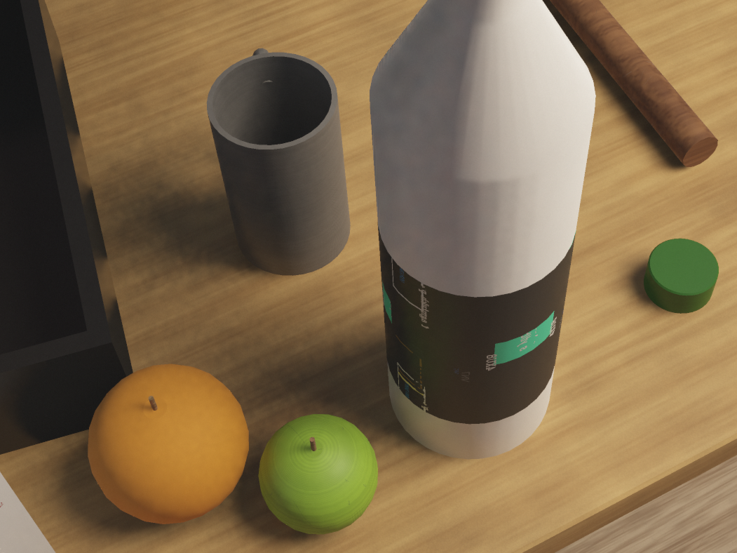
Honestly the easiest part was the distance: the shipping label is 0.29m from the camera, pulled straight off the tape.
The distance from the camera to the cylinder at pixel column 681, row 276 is 0.67m.
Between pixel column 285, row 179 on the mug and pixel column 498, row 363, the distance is 0.16m.
